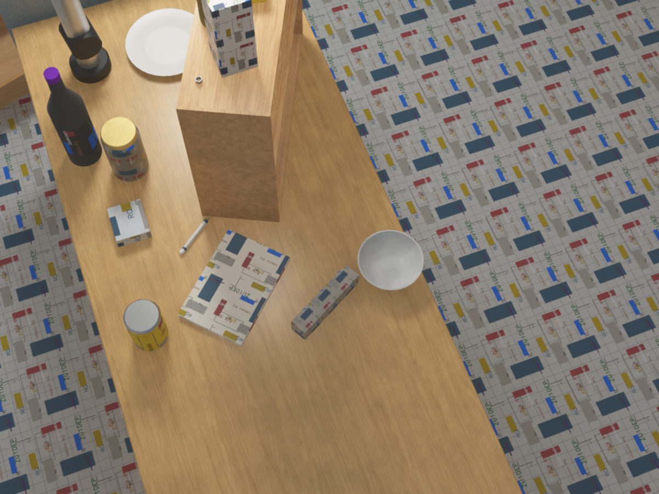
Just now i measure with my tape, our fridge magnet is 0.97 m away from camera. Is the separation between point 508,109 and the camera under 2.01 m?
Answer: no
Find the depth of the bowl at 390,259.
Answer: In camera coordinates, the bowl at 390,259 has a depth of 2.02 m.
